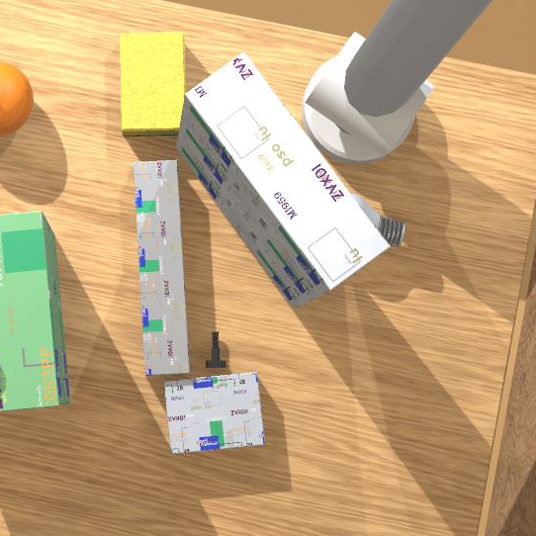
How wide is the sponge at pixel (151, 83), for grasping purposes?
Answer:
approx. 0.06 m
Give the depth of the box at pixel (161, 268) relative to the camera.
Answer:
approx. 1.6 m
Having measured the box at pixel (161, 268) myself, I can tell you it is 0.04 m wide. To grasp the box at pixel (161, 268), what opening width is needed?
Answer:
0.04 m
